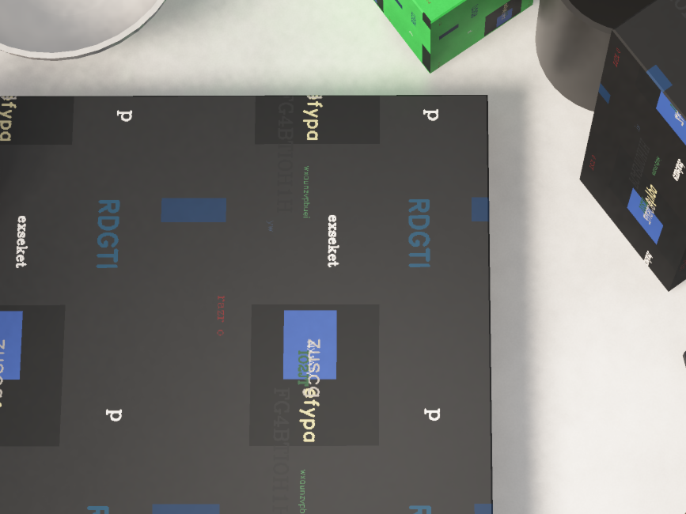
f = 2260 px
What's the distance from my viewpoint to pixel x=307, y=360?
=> ~42.9 inches
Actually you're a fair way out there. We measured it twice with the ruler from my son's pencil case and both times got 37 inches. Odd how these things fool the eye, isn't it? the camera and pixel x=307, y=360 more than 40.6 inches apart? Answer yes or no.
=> no
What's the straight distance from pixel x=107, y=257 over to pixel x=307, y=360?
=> ~3.8 inches
